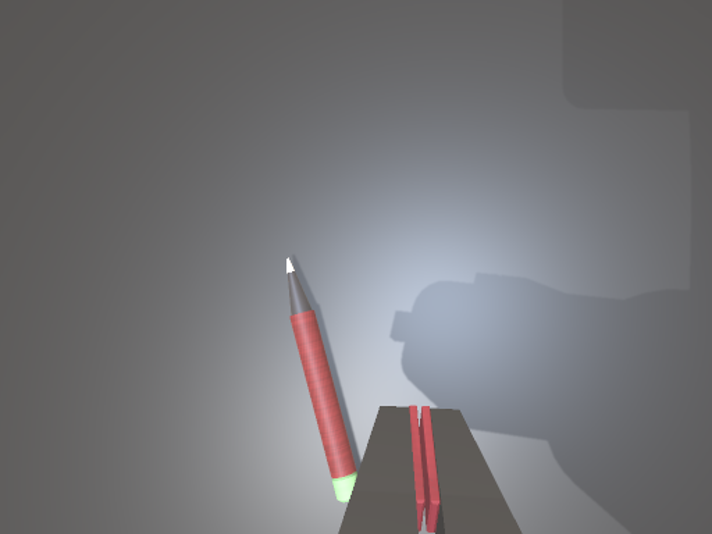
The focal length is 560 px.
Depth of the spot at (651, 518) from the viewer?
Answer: 194 mm
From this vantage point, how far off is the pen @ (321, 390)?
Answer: 209 mm
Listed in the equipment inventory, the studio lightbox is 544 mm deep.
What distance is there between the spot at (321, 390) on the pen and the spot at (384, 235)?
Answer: 63 mm
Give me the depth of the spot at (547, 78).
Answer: 206 mm
